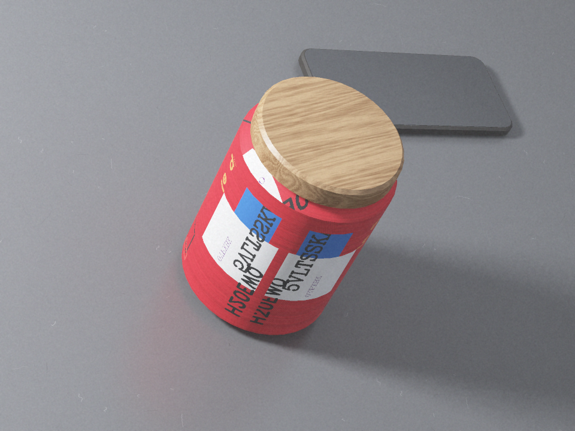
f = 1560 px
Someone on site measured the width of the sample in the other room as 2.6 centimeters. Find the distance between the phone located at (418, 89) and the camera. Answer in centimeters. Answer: 105.4 centimetres
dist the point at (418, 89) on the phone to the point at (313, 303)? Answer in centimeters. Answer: 24.5 centimetres
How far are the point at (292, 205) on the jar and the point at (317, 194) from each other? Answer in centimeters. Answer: 1.5 centimetres
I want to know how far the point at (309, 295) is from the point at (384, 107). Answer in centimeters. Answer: 21.9 centimetres
